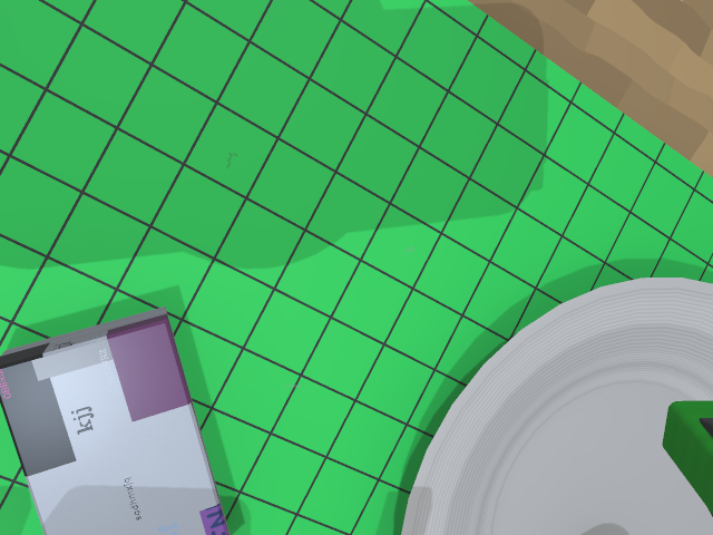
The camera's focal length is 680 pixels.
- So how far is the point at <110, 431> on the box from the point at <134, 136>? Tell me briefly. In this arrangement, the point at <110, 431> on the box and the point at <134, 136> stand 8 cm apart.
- I'll go with the given 8 cm.
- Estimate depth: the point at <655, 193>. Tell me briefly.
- The depth is 24.1 cm.
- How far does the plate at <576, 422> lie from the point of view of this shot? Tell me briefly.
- The depth is 23.6 cm.
